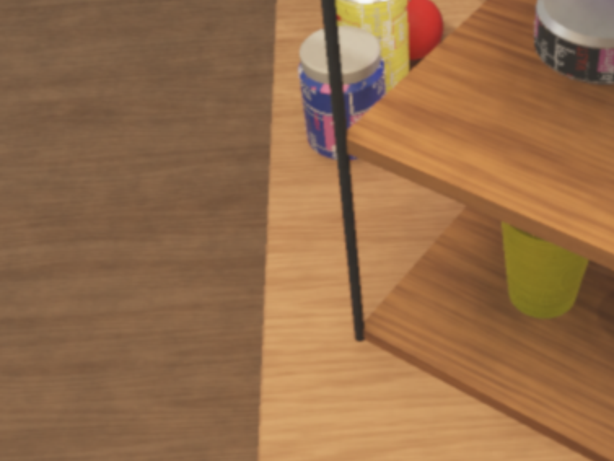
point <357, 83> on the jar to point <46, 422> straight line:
88.5 cm.
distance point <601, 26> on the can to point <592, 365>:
24 cm.
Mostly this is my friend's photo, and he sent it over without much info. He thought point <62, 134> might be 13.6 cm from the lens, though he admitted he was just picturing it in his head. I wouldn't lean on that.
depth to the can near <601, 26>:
60.2 cm.
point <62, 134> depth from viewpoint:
195.9 cm.
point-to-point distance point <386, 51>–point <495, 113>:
29.4 cm.
